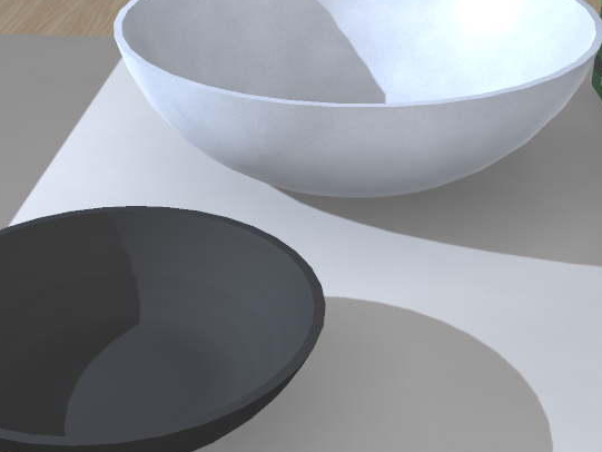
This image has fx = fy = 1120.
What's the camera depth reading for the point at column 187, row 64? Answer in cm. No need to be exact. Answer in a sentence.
Seen from the camera, the point at column 187, row 64 lies at a depth of 46 cm.
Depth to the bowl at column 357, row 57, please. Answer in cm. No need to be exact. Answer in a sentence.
The bowl at column 357, row 57 is at a depth of 49 cm.
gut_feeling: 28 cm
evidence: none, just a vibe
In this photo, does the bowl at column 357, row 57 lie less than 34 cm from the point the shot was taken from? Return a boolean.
False
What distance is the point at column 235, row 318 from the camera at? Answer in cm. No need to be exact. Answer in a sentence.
Measured from the camera, the point at column 235, row 318 is 32 cm away.
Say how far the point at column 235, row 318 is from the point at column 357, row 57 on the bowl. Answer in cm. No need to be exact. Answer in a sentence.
A string stretched from the point at column 357, row 57 on the bowl to the point at column 235, row 318 would measure 20 cm.
